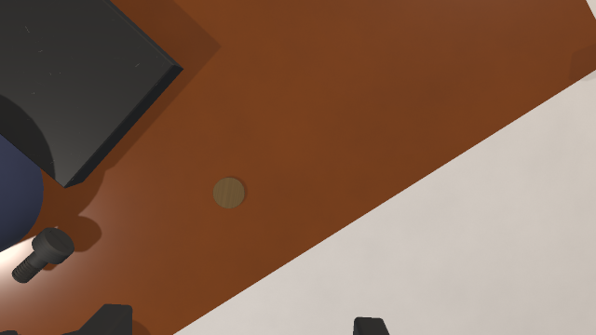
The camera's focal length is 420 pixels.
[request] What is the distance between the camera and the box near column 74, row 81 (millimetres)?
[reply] 238 millimetres
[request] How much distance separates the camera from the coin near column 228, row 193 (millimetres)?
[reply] 271 millimetres
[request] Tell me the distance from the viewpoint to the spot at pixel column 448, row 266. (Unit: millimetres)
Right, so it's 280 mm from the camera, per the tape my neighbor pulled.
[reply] 280 millimetres
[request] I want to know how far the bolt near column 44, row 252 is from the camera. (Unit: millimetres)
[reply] 248 millimetres
